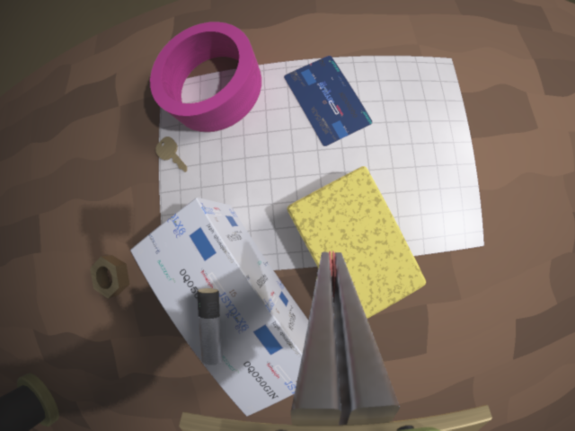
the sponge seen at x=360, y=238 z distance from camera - 8.8 inches
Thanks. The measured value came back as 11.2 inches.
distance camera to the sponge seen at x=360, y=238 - 11.2 inches
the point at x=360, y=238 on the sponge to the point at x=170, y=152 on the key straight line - 10.1 inches
